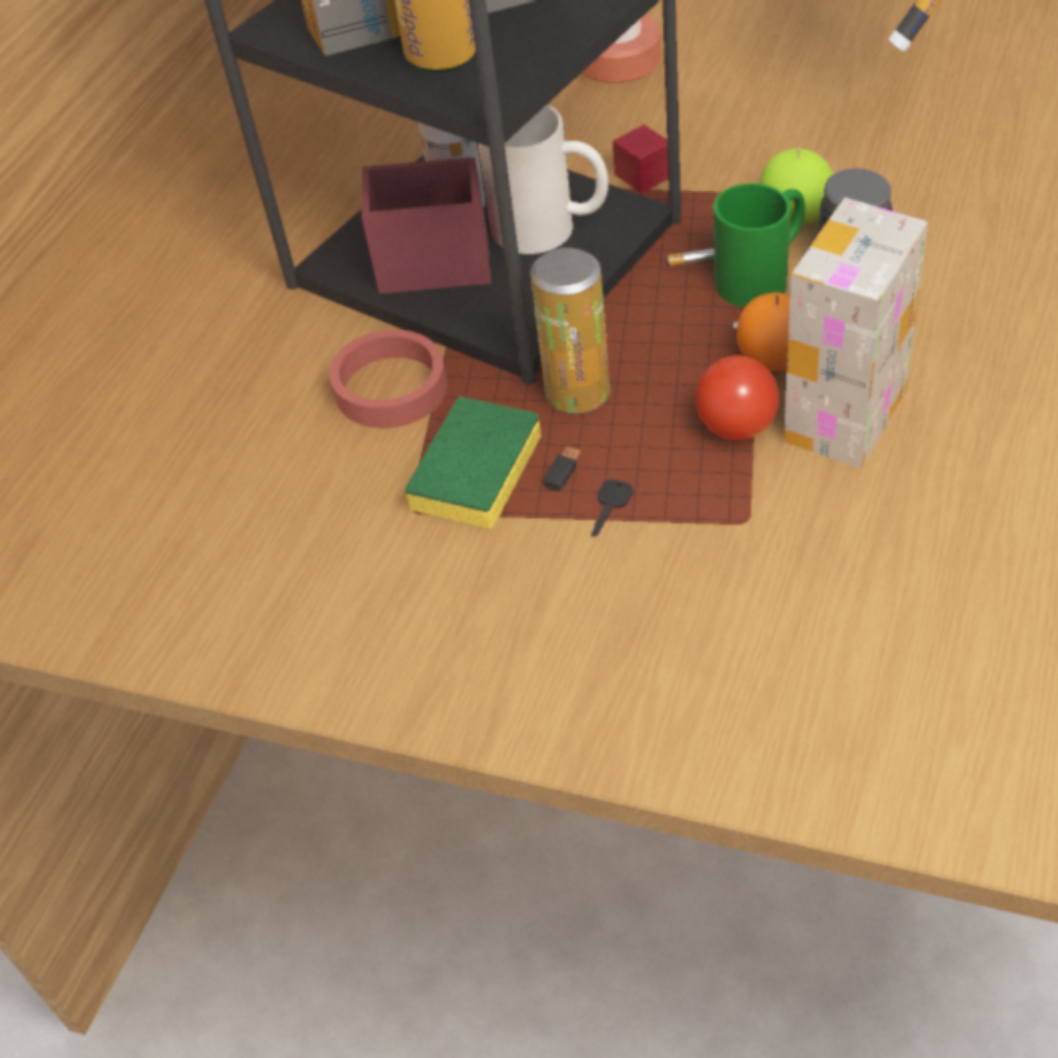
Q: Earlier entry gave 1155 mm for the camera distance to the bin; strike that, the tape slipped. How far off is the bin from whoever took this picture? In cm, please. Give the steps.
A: Actual size ≈ 9.8 cm
Edges: (365, 230), (483, 219)
Size in the image = √((483 - 365)² + (230 - 219)²) = 119 px
Focal length ≈ 1510 px
Depth = focal length · actual size / size in the image = 1510 · 9.8 / 119 = 124.4 cm
